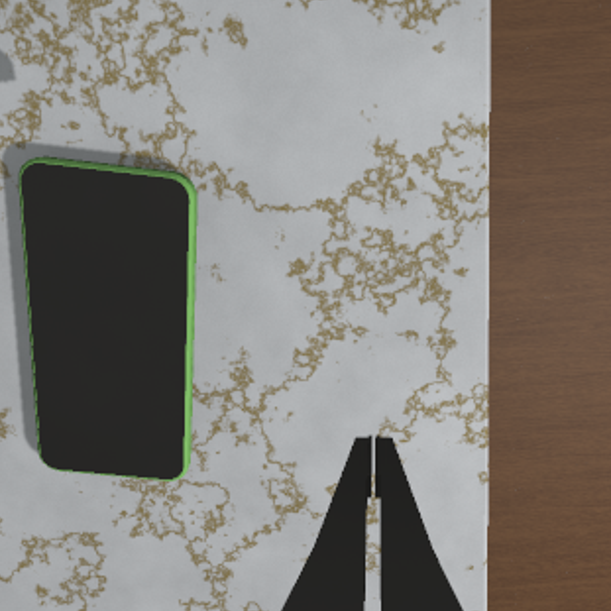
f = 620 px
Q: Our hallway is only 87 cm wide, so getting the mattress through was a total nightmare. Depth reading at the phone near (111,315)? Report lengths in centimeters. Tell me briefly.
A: The phone near (111,315) sits about 28.6 cm away.
